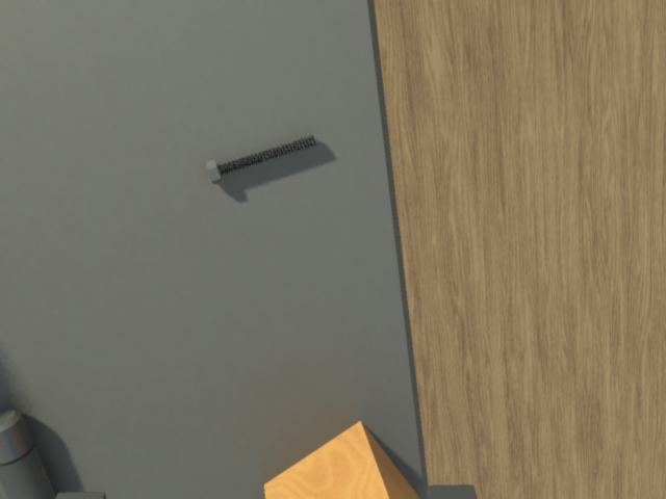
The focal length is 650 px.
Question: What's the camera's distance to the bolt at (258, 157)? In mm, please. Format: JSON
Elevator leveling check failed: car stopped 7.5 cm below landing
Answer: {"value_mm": 145}

